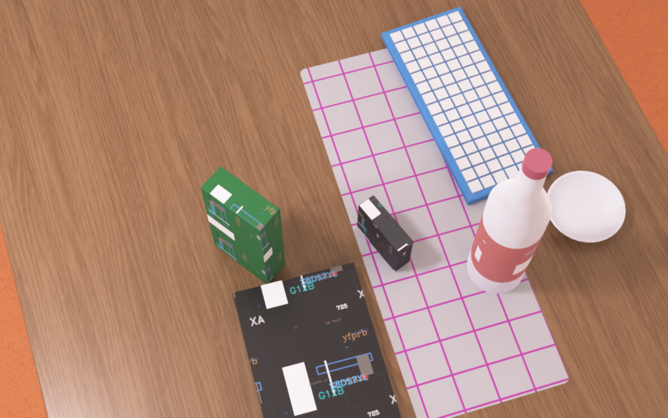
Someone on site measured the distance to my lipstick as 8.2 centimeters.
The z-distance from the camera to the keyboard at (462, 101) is 143.8 centimeters.
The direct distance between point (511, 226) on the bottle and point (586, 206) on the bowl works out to 26.9 centimeters.
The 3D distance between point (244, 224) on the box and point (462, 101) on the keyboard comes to 41.5 centimeters.
